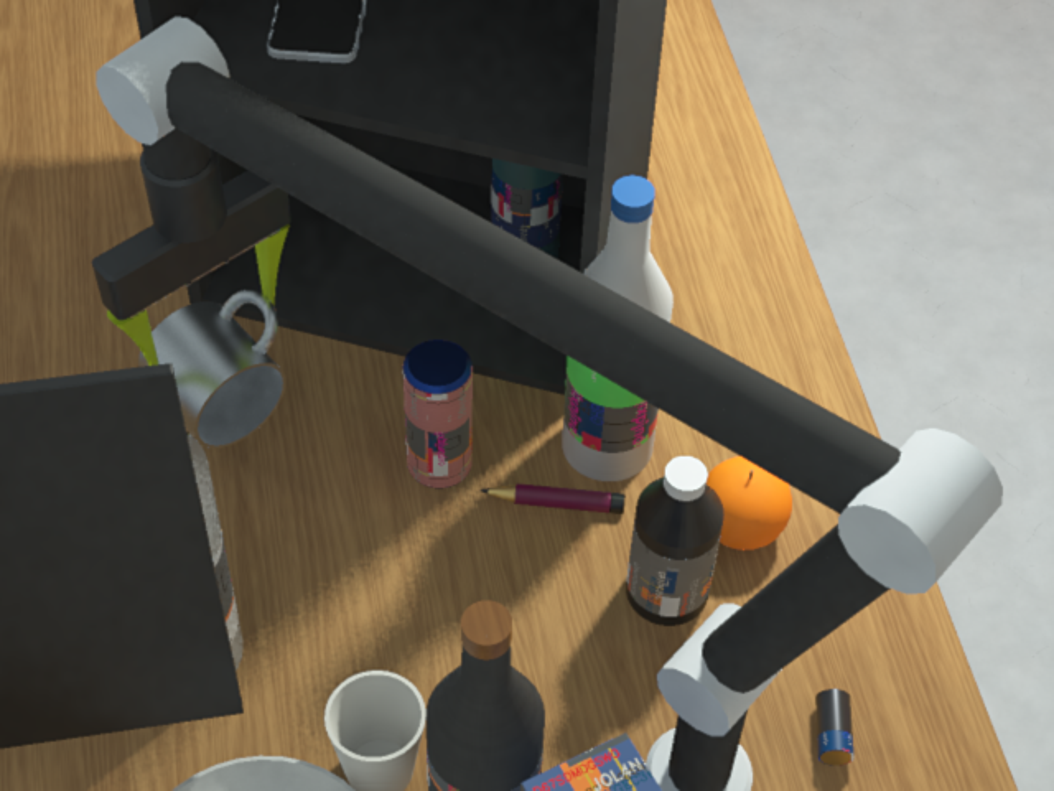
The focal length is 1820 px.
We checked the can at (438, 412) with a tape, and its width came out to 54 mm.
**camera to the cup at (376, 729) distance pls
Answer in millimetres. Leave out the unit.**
1406

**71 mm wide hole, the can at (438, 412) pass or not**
Yes

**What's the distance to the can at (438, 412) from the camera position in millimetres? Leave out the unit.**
1476

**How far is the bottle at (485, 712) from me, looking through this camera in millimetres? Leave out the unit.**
1170

